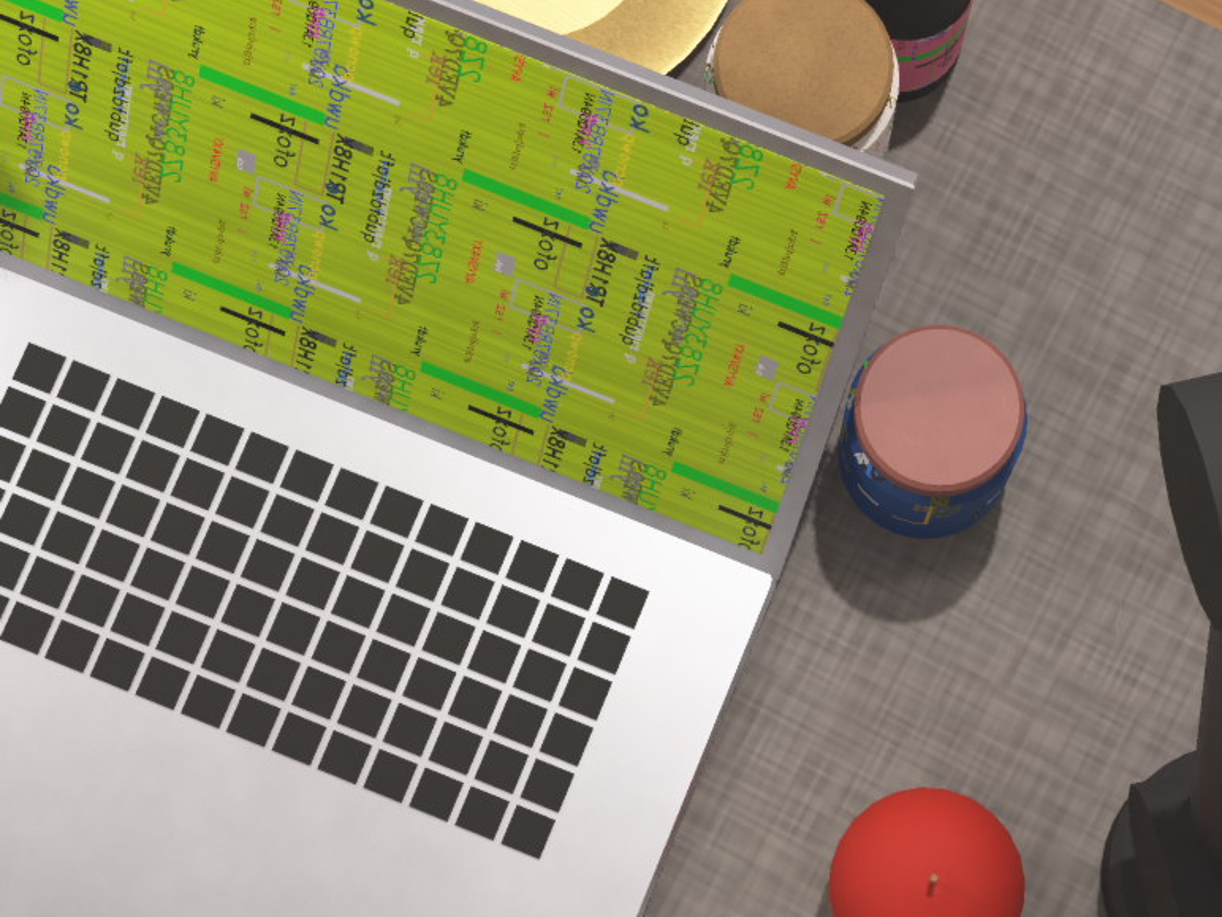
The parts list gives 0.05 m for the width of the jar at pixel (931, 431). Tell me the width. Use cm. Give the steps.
Physical size = 5.0 cm, as given
So the width is 5.0 cm.
